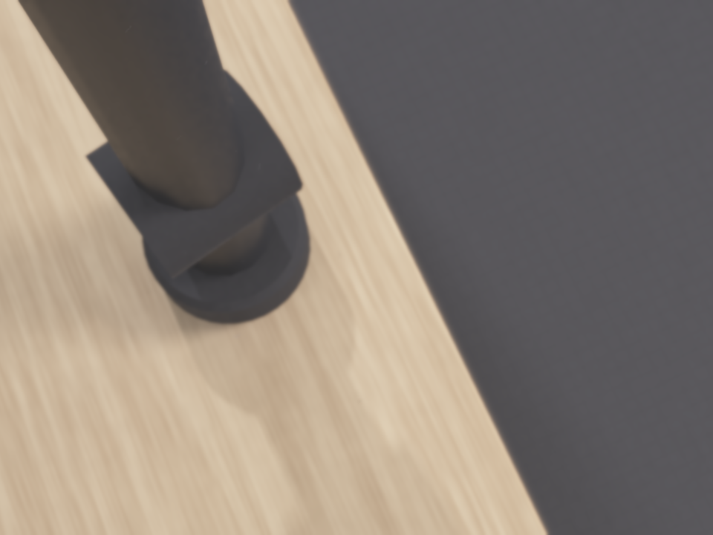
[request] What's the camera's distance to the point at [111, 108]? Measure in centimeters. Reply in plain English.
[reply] Maybe 36 centimeters.
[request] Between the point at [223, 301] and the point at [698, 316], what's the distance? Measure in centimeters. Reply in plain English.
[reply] Approximately 102 centimeters.
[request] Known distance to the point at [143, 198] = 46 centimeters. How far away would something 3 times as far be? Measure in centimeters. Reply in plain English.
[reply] That comes to 138 centimeters.
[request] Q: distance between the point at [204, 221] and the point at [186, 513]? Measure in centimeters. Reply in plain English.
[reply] It comes to 18 centimeters.
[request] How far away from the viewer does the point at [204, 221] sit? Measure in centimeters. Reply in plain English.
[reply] Depth: 47 centimeters.
